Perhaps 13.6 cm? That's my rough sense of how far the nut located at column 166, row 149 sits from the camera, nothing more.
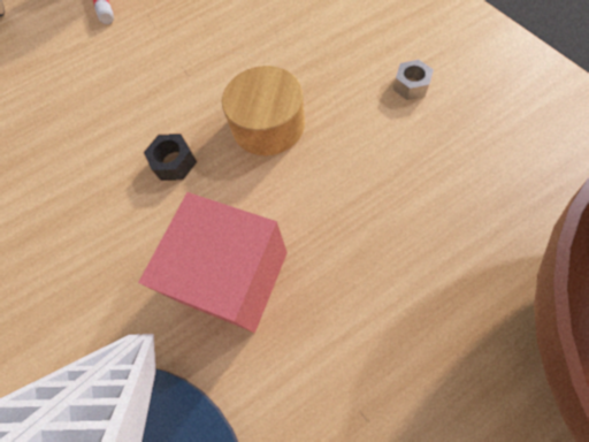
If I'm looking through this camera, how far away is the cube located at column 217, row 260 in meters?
0.117 m
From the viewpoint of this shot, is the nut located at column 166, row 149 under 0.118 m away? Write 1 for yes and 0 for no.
0
